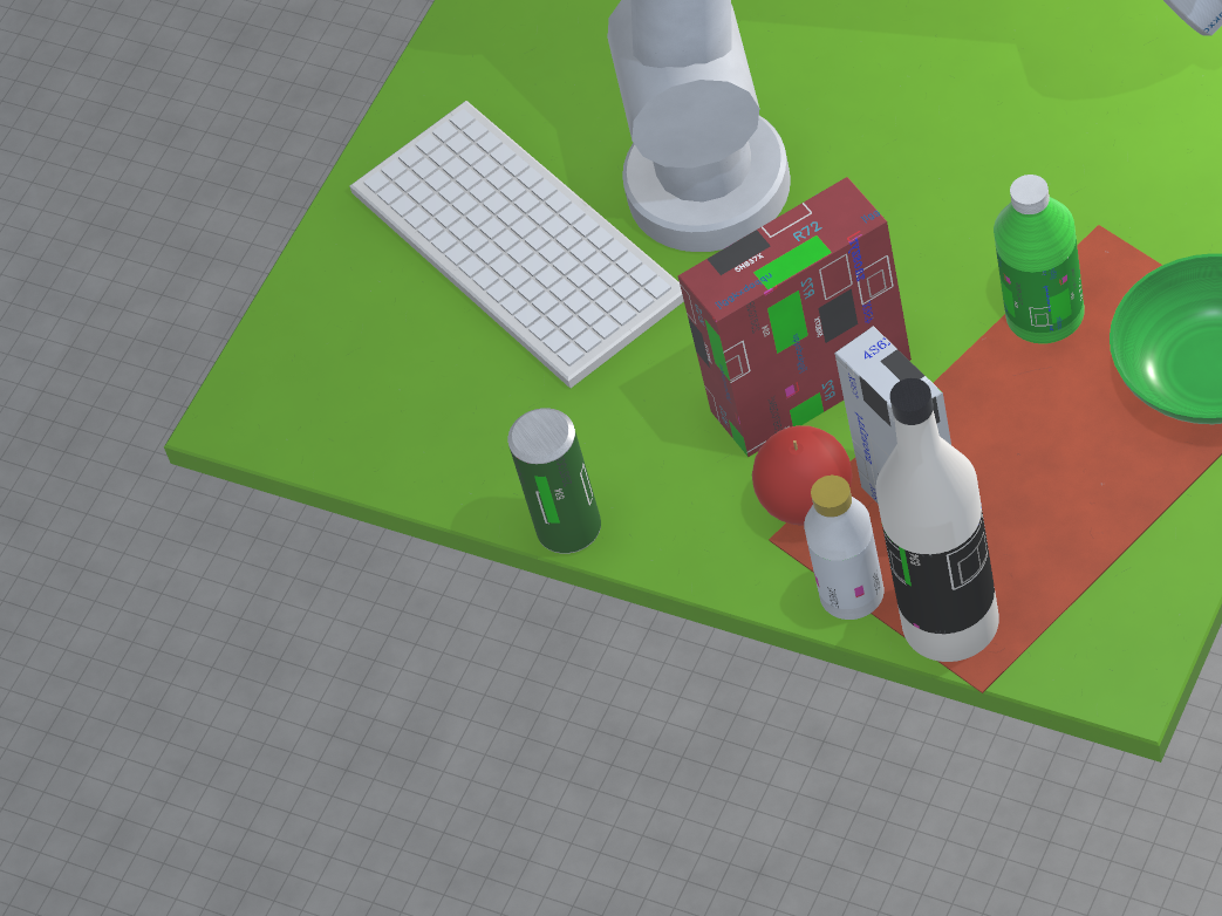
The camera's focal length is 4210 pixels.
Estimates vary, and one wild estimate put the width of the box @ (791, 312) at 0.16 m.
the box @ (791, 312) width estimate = 0.18 m
